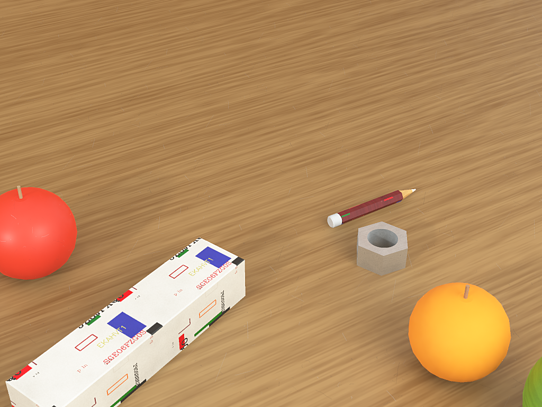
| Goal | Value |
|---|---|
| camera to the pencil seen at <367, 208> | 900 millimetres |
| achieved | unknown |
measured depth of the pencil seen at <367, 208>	699 millimetres
